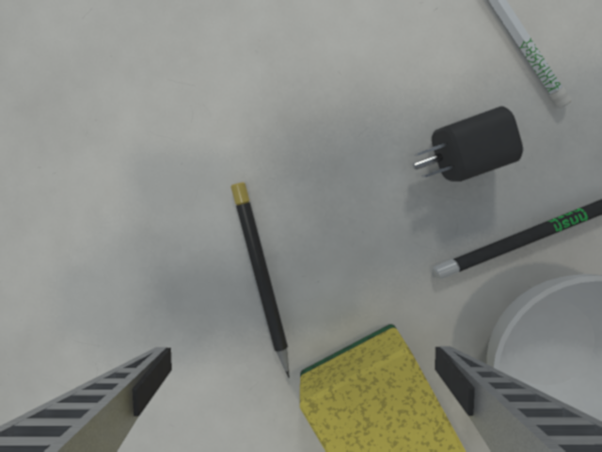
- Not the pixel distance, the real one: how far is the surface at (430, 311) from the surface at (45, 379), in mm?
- approx 257 millimeters
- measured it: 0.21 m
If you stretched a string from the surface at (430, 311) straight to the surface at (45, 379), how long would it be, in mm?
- 210 millimeters
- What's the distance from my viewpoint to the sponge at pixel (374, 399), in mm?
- Depth: 170 millimeters.
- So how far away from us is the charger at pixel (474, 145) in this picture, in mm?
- It's 160 millimeters away.
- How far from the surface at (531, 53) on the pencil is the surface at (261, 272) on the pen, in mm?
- It comes to 166 millimeters.
